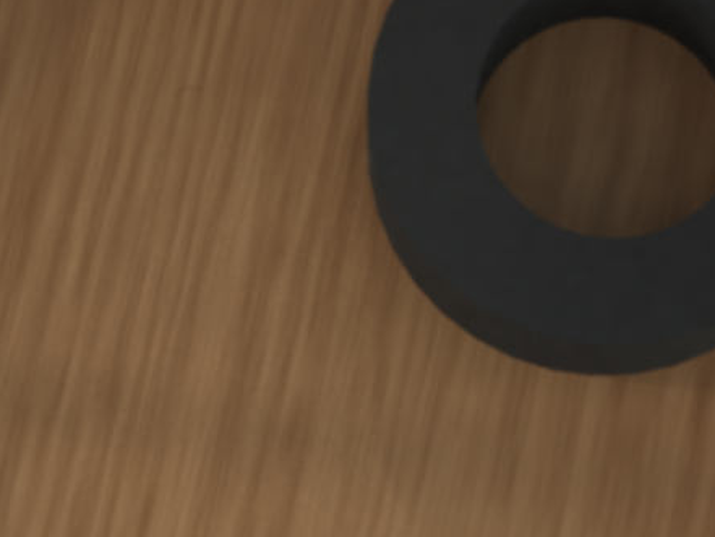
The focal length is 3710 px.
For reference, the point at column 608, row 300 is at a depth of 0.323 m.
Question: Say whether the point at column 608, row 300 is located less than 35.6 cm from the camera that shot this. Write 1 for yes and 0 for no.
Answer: 1

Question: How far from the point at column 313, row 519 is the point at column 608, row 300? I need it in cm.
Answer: I get 3.4 cm.

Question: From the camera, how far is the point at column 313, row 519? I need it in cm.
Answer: 33.3 cm.

